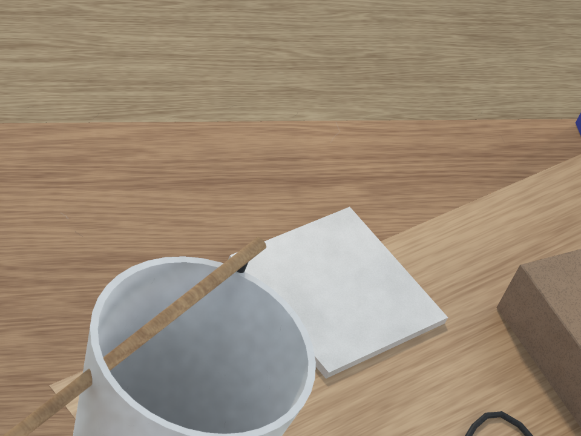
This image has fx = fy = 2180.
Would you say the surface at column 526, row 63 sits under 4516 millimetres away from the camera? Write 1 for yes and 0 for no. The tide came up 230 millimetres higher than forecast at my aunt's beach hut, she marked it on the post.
1
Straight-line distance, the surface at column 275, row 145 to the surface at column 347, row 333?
163 millimetres
